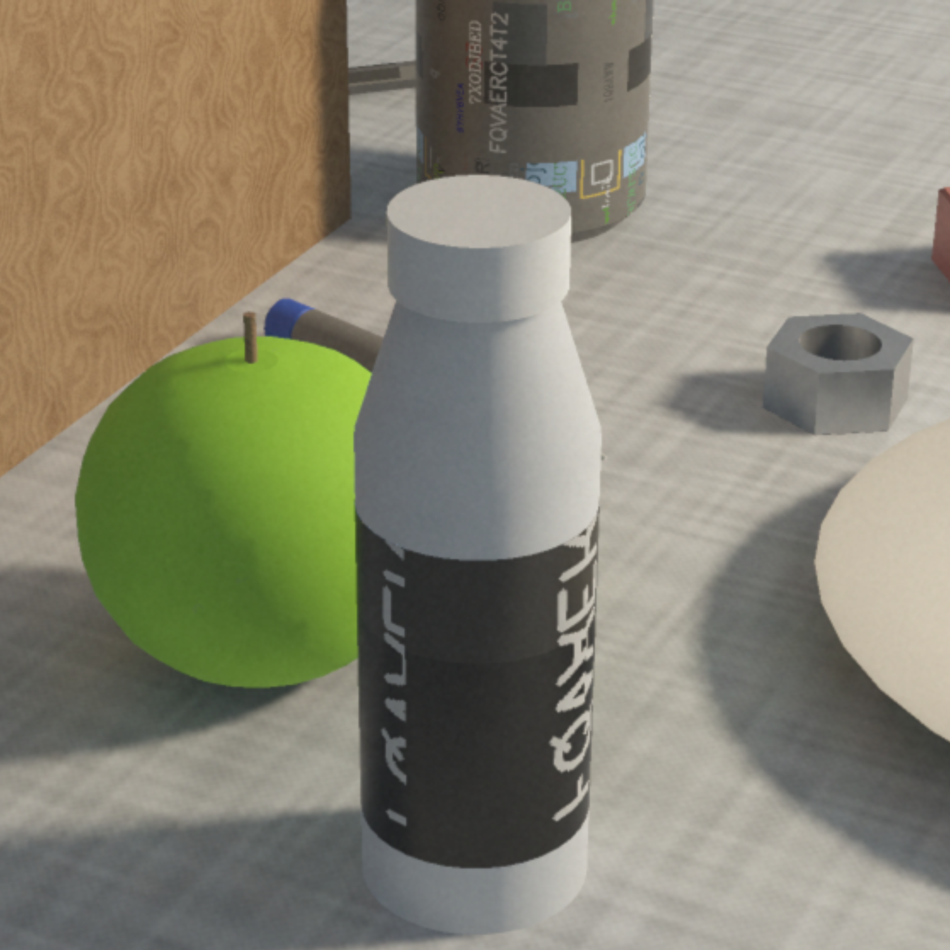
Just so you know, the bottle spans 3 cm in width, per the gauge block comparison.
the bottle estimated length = 10 cm
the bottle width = 3 cm
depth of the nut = 47 cm
